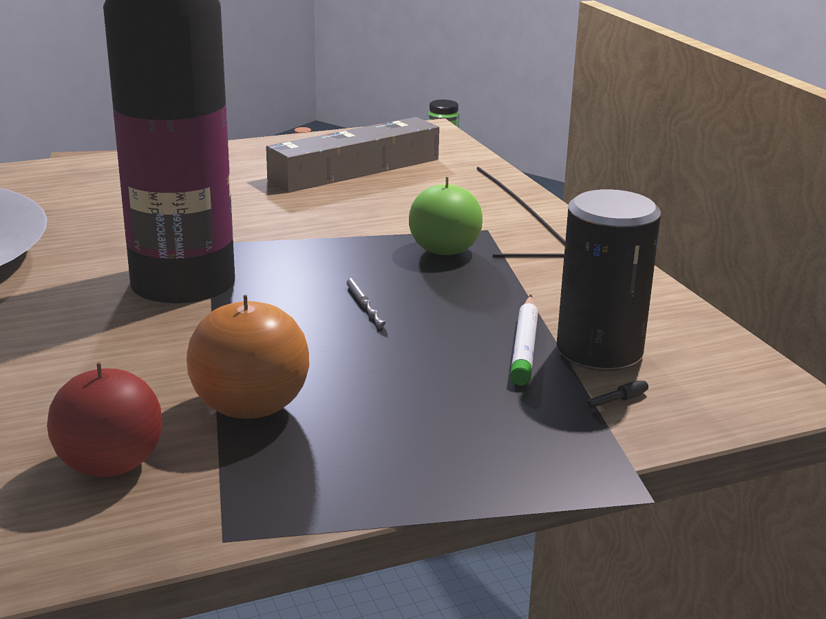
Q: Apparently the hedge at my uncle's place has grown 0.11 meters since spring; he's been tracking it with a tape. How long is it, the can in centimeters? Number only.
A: 13.3
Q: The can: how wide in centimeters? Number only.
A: 6.4
